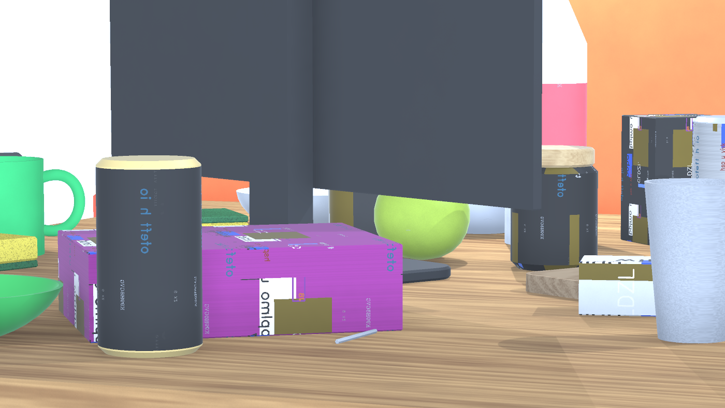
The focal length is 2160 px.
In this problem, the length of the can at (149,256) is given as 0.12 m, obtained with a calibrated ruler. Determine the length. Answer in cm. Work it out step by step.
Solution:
Real size = 12.0 cm (your figure)
No estimate is needed, so the answer is 12.0 cm.
